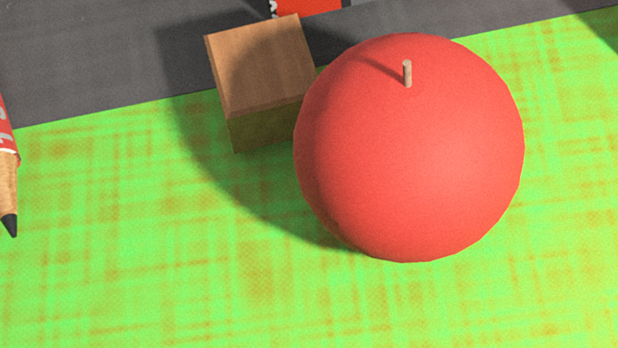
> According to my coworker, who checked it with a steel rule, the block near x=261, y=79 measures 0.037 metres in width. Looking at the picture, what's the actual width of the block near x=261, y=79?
0.037 metres
